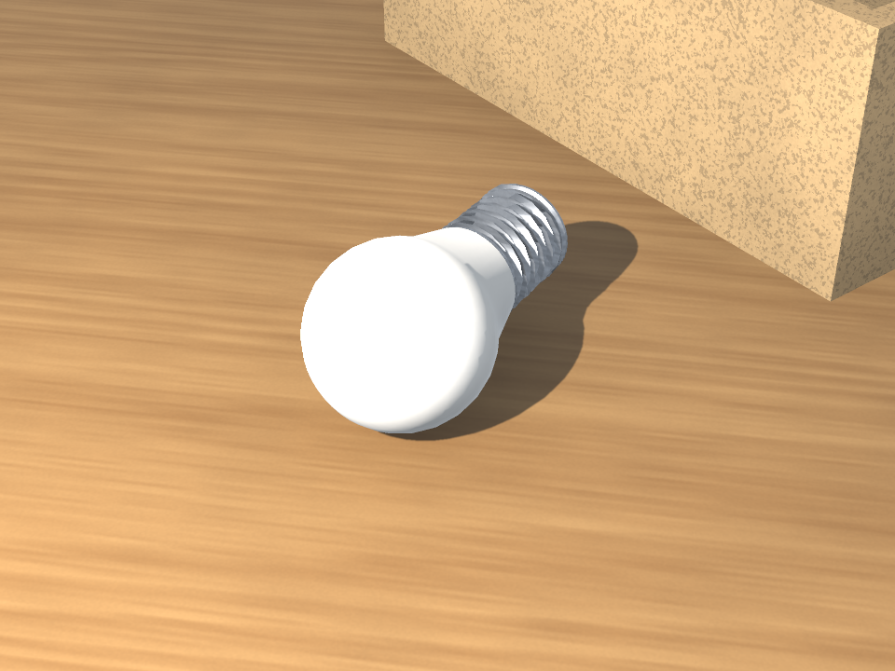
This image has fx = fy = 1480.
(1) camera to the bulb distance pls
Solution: Around 0.31m.
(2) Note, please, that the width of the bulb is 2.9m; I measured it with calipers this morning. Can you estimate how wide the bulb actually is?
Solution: That 2.9m doesn't fit this picture. I'd estimate 0.038m.
